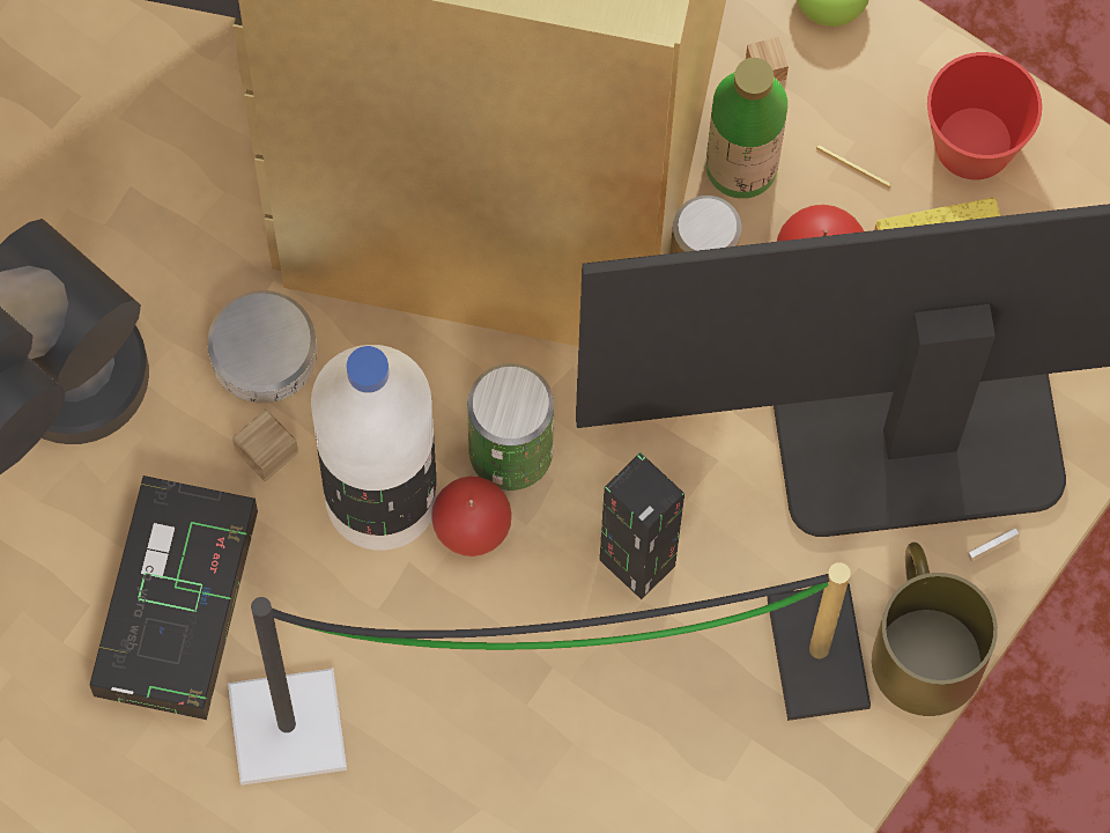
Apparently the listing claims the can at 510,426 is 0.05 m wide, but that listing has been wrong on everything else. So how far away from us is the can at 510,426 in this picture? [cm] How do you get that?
True size: about 6.4 cm
Endpoints: (468, 426), (553, 426)
Size in the image = 553 - 468 = 85 px
Focal length: about 4070 px
Distance = focal length * true size / size in the image = 4070 * 6.4 / 85 = 306.4 cm
